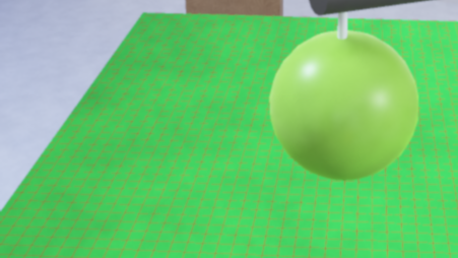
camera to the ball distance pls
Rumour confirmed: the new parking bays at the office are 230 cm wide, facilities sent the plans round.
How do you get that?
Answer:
True span ≈ 4.1 cm
Opposite edges: (270, 105), (417, 105)
Span in the image = 417 − 270 = 147 px
Focal length ≈ 840 px
Depth = focal length × true span ÷ span in the image = 840 × 4.1 ÷ 147 = 23.4 cm
